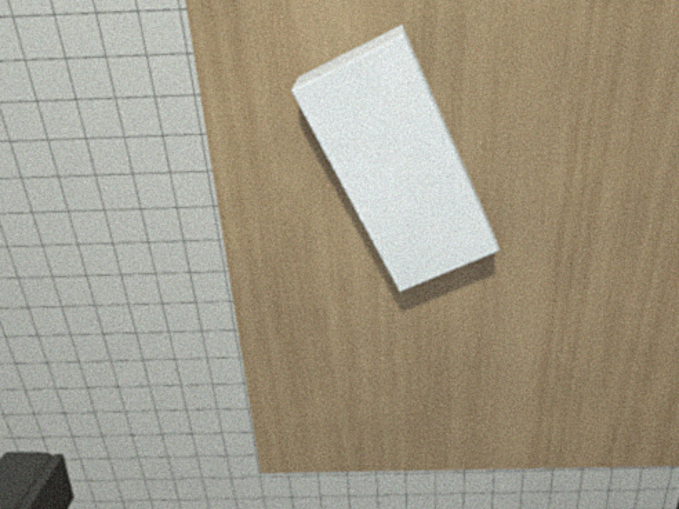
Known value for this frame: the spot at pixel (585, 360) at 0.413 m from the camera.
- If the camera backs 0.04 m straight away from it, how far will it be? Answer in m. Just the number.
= 0.453
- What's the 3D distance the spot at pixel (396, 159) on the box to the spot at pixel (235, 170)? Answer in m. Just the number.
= 0.095
